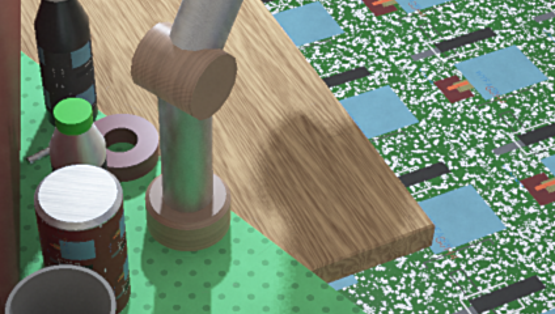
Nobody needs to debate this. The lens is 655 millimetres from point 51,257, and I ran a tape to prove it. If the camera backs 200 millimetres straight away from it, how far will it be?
855 millimetres.
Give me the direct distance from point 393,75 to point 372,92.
~44 millimetres.
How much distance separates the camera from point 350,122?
~822 millimetres.
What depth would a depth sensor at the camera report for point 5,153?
~691 millimetres.
